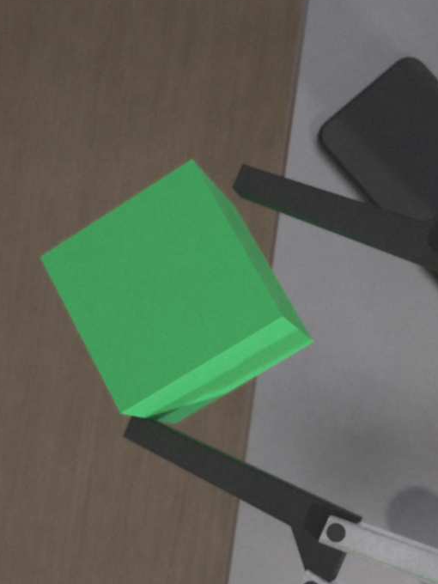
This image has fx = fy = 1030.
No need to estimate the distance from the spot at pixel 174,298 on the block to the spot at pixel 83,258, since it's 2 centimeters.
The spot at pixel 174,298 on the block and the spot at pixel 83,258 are 2 centimeters apart.
